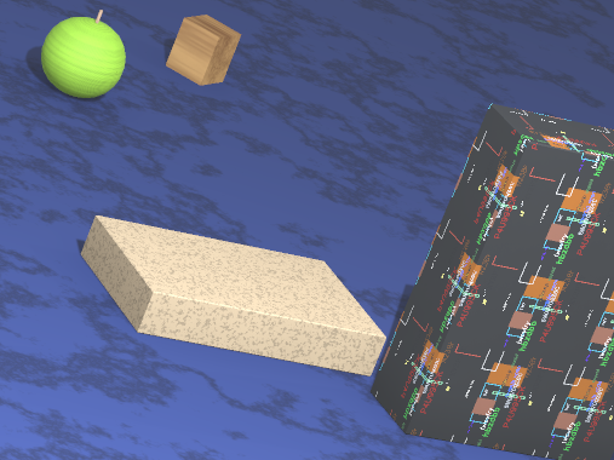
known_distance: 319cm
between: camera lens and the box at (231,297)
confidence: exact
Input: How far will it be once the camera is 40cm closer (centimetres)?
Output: 279cm.
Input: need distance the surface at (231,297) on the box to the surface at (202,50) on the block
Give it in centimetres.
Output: Around 52cm.
